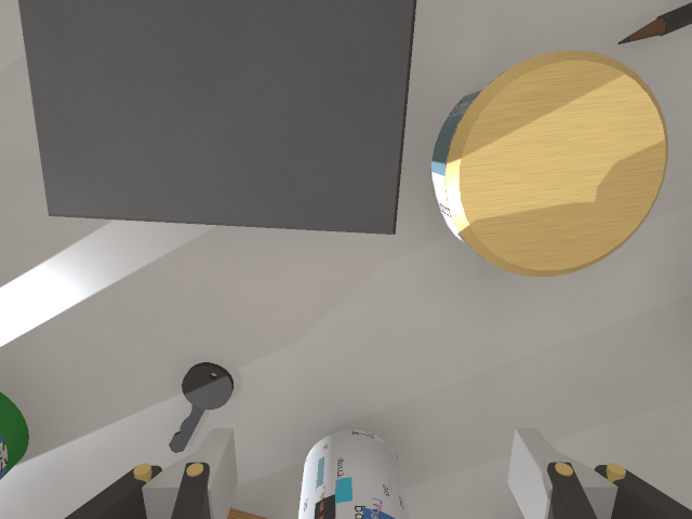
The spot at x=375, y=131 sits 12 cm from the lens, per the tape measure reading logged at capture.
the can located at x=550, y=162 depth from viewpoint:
19.7 cm
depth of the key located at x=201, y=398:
27.8 cm
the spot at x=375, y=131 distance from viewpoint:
12 cm
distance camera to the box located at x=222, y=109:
11.8 cm
